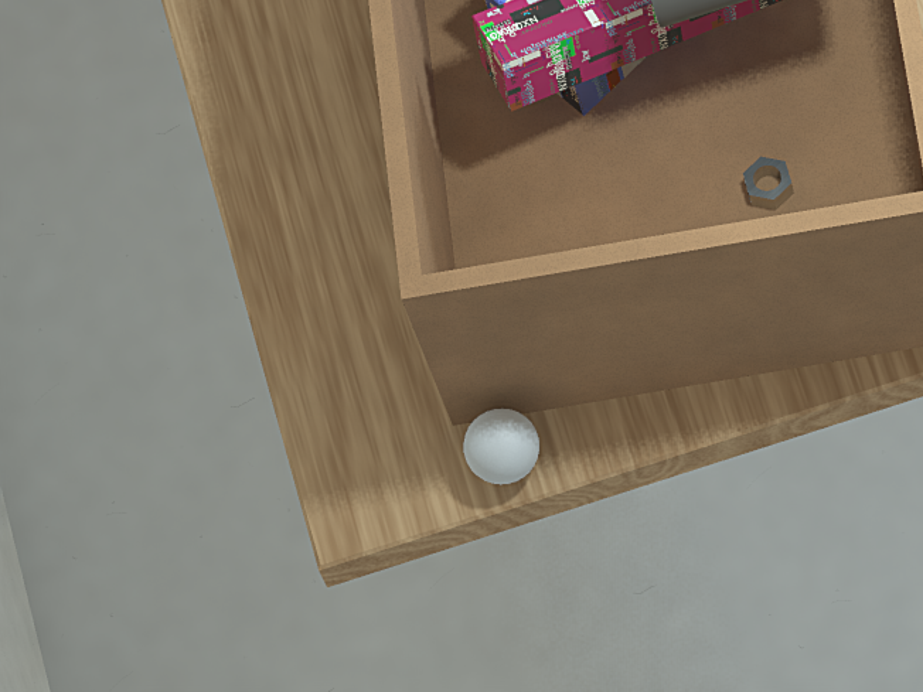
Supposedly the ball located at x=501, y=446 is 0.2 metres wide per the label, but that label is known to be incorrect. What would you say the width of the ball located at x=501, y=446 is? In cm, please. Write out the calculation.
Distance from the camera ~ 247.1 cm
Endpoints: (465, 446), (538, 446)
Span in the image = 538 - 465 = 73 px
Focal length ~ 4410 px
True span = distance from the camera * span in the image / focal length = 247.1 * 73 / 4410 = 4.1 cm
